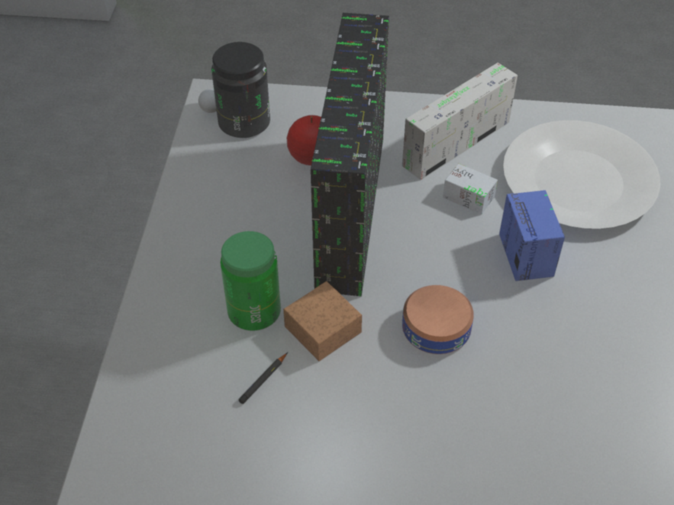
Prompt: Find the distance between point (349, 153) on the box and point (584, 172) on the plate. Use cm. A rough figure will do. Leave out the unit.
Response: 44

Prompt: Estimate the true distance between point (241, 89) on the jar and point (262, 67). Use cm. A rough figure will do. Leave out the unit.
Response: 4

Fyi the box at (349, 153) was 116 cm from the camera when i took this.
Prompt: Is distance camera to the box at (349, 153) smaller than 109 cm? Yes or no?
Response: no

